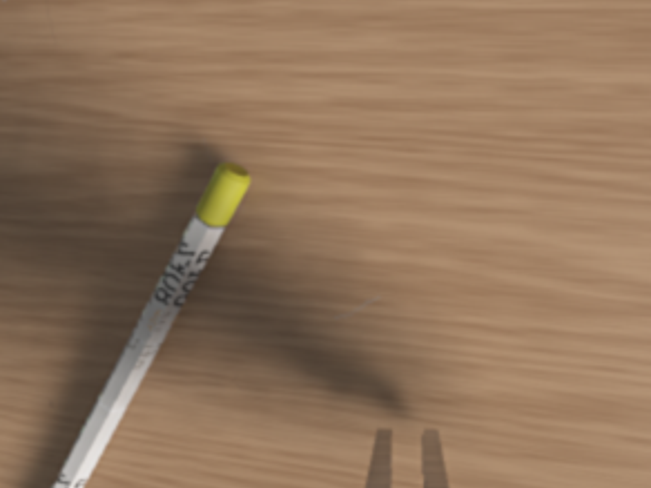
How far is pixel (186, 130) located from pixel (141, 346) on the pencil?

2in

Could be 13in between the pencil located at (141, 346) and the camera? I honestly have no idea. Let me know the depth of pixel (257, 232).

5.5in

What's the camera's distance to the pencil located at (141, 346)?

5.9in

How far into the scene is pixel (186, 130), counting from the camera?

5.4in

